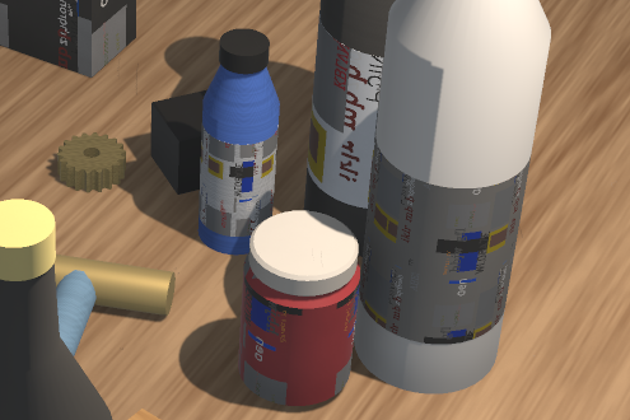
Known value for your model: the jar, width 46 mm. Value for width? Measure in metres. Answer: 0.046 m
